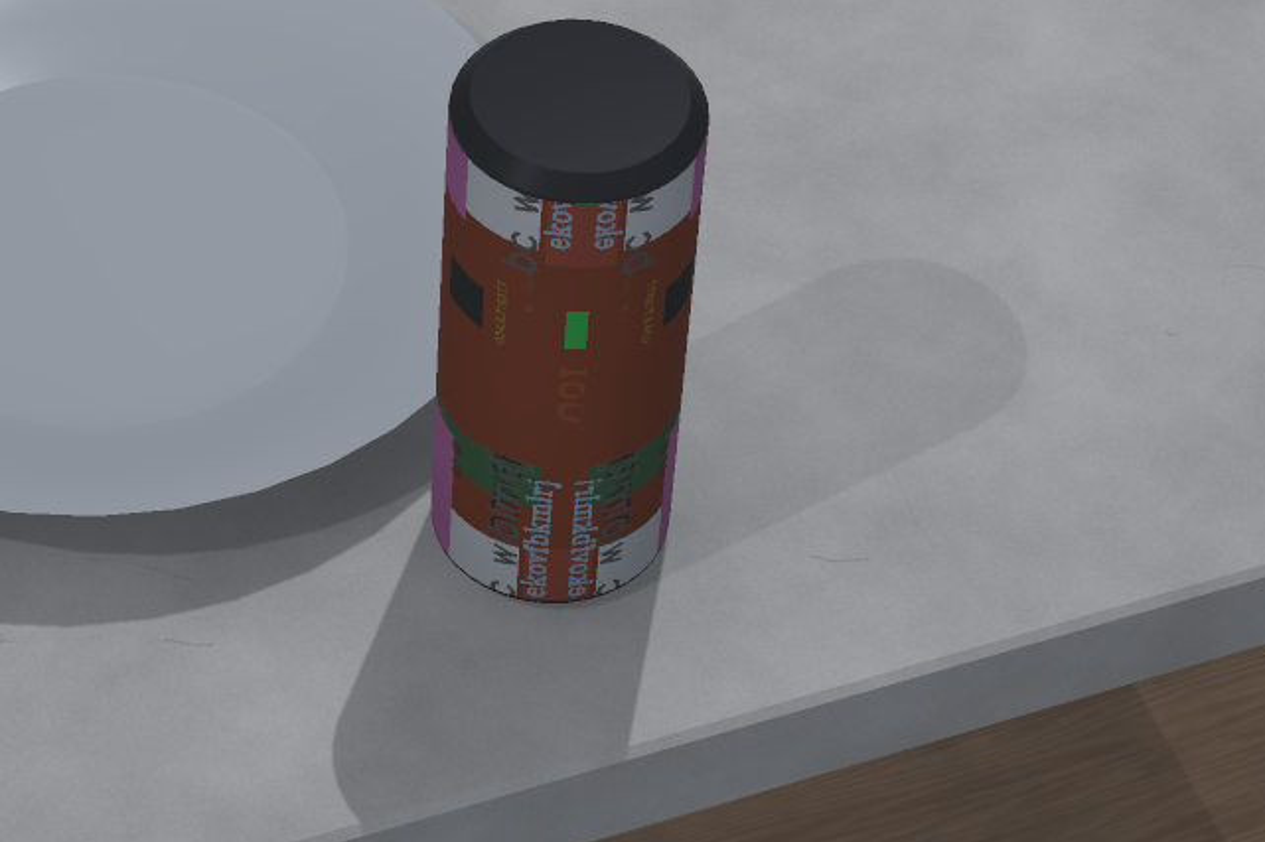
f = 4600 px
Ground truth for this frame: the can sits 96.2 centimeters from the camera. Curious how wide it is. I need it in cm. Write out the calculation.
Depth = 96.2 cm (given)
Edge pixels: (441, 306), (689, 316)
Size in pixels = sqrt((689 - 441)^2 + (316 - 306)^2) = 248 px
Real size = depth * size in pixels / focal length = 96.2 * 248 / 4600 = 5.2 cm
